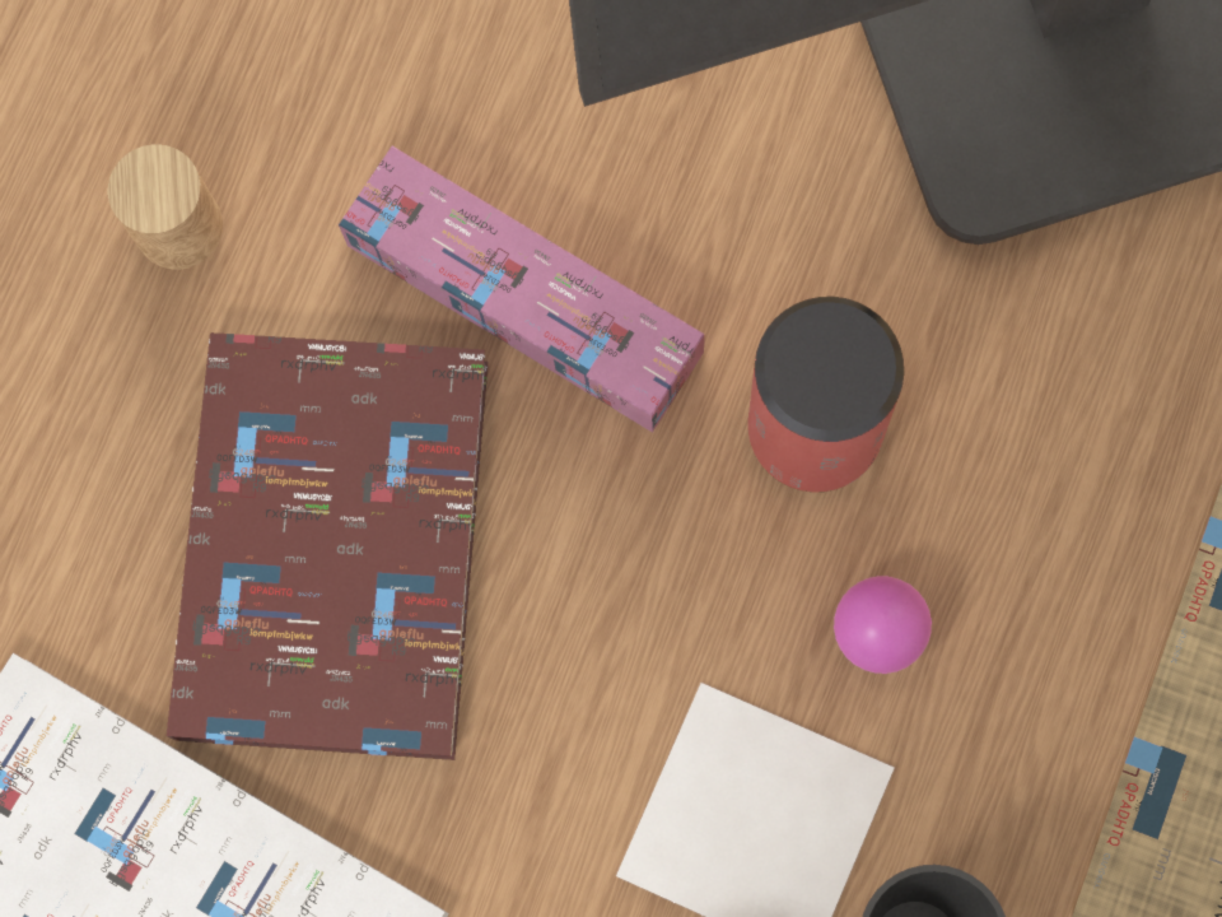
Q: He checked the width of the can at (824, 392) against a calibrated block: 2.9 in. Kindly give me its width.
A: 2.9 in wide.
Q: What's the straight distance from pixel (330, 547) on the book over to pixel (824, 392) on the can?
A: I get 11.6 in.
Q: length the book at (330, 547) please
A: 9 in end to end.
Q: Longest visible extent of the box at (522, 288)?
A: 8.3 in.
